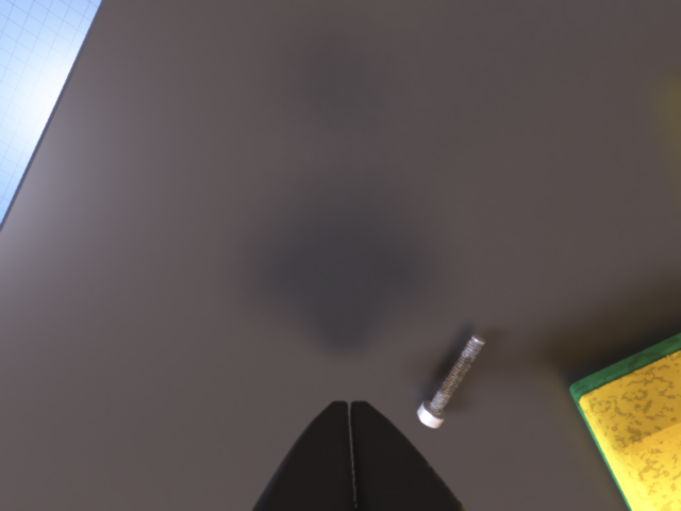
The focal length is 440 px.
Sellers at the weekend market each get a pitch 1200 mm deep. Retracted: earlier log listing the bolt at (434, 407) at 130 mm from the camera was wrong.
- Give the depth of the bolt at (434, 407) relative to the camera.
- 162 mm.
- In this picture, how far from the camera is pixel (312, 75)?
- 126 mm.
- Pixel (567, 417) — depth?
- 174 mm.
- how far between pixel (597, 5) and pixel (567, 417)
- 144 mm.
